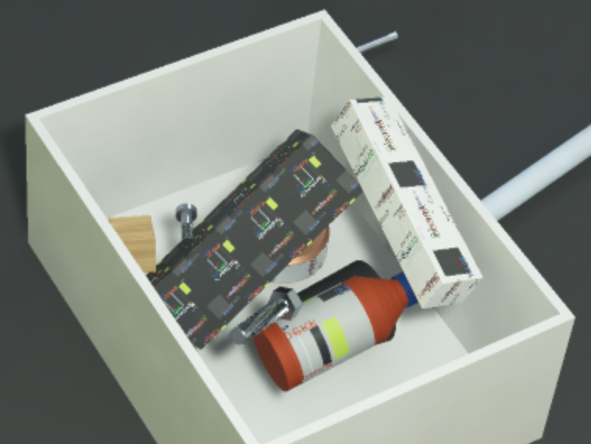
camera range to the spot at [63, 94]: 2.14 m
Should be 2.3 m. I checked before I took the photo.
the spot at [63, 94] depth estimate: 2.3 m
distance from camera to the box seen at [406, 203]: 1.98 m
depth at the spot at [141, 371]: 1.99 m
